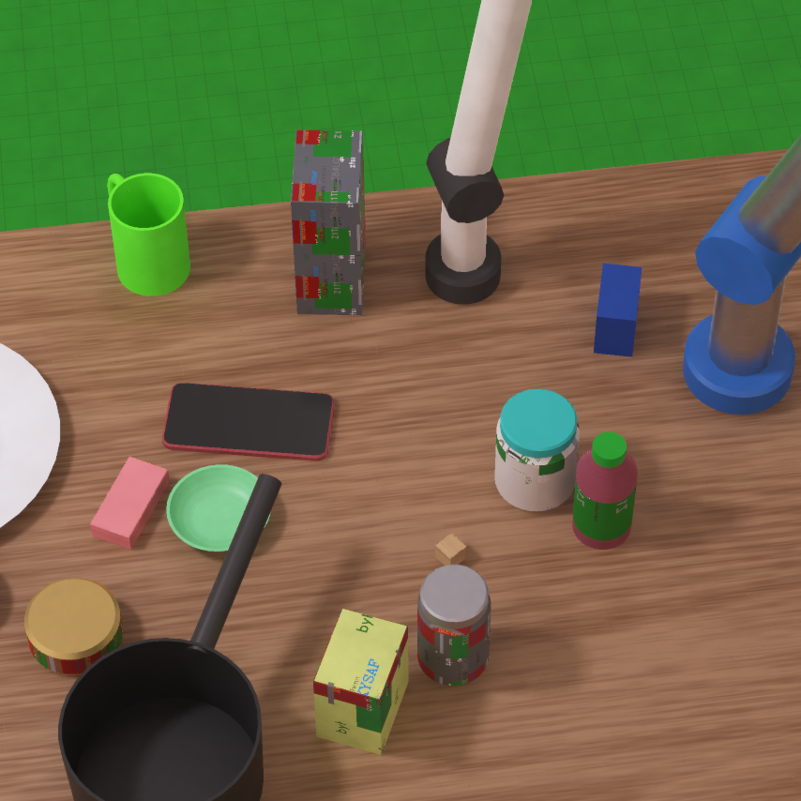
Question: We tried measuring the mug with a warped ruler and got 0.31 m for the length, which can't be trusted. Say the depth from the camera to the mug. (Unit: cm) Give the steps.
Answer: Physical span ≈ 12.0 cm
Edge pixels: (142, 173), (155, 295)
Apparent span = √((155 − 142)² + (295 − 173)²) = 123 px
Focal length ≈ 2730 px
Depth = focal length × physical span / apparent span = 2730 × 12.0 / 123 = 266.3 cm
